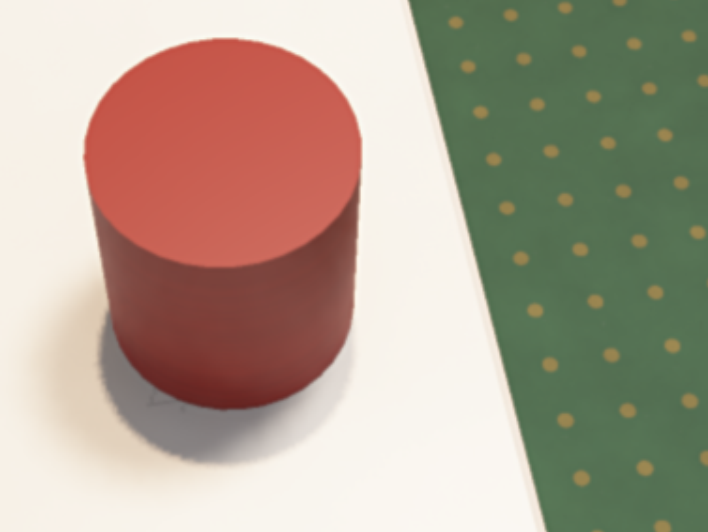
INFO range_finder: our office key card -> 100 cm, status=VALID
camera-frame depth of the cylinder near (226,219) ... 28 cm
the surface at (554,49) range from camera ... 138.1 cm
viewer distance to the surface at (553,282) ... 127.1 cm
